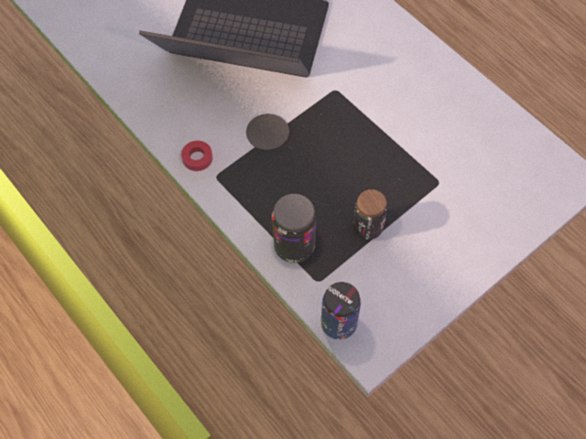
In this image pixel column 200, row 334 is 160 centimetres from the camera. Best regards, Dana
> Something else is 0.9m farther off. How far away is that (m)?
2.5
